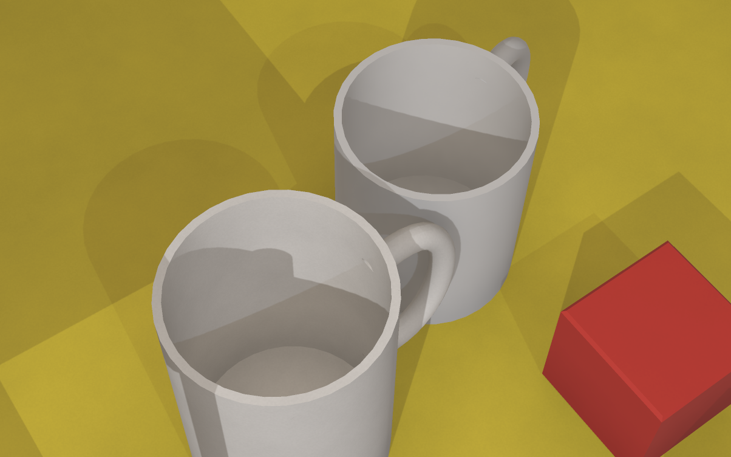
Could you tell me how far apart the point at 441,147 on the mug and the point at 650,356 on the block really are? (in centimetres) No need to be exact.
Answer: 14
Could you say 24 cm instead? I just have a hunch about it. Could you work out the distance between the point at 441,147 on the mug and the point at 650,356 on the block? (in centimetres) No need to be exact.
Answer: 14
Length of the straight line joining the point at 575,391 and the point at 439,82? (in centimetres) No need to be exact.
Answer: 13
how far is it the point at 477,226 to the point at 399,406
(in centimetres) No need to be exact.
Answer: 9
